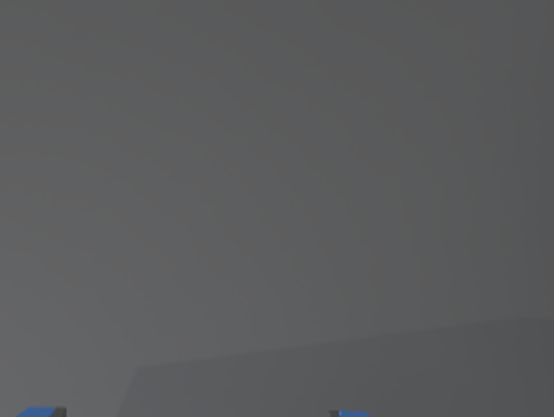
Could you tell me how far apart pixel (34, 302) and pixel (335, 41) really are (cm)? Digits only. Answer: 7.1
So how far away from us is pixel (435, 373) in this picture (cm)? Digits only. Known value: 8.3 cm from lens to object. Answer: 8.3
